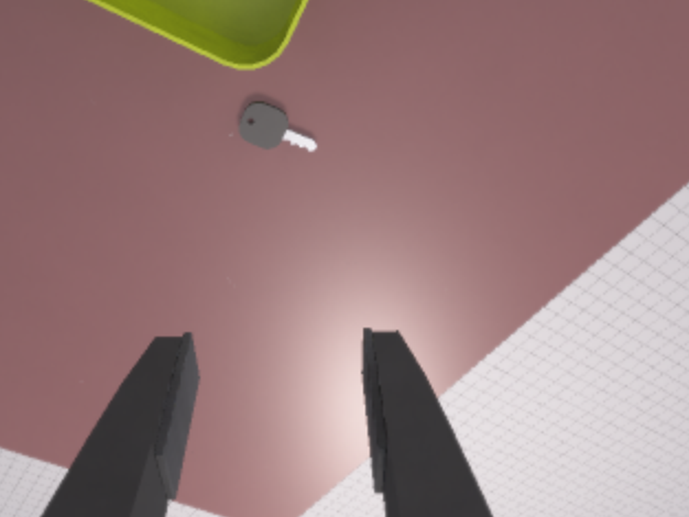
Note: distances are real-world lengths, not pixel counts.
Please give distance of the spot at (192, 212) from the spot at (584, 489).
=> 193.3 cm
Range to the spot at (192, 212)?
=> 37.3 cm
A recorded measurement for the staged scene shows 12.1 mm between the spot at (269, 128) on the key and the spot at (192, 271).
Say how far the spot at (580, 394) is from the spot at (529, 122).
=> 146.9 cm
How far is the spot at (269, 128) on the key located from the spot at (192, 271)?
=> Roughly 12.1 cm. The 12.1 mm figure must have the wrong number or unit.
